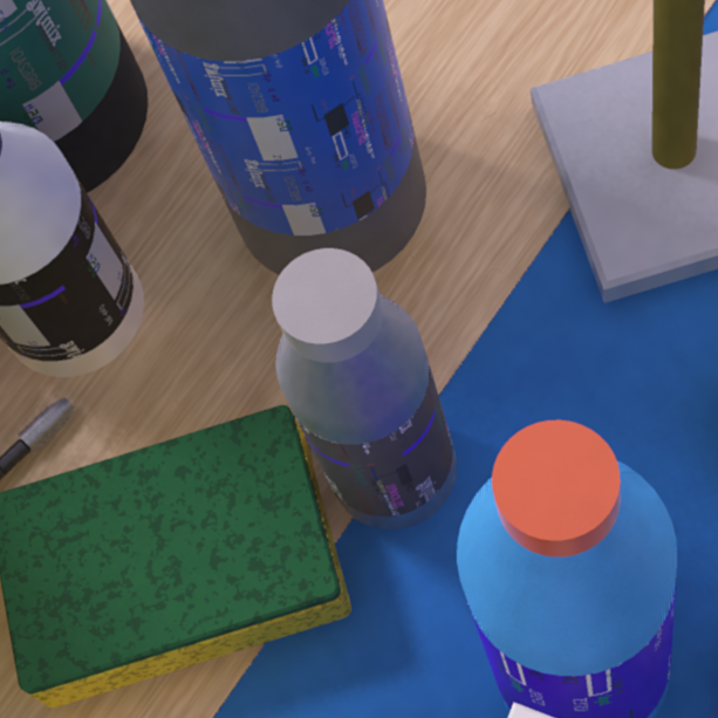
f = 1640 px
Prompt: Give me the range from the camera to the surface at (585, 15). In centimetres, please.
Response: Roughly 65.6 cm.

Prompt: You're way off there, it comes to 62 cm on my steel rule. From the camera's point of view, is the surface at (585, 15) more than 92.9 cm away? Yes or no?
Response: No.

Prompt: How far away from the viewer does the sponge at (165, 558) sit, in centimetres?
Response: Roughly 52.8 cm.

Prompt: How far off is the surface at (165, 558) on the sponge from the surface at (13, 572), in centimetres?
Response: Roughly 5.1 cm.

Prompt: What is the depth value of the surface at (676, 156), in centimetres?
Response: Roughly 56.3 cm.

